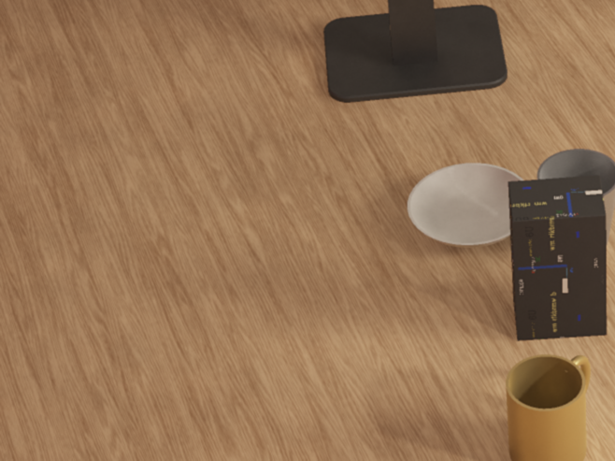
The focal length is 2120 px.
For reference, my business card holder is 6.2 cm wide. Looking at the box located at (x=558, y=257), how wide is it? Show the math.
Distance from the camera ~ 215.5 cm
Edge pixels: (511, 260), (605, 255)
Size in pixels = sqrt((605 - 511)**2 + (260 - 255)**2) = 94 px
Real size = distance from the camera * size in pixels / focal length = 215.5 * 94 / 2120 = 9.6 cm
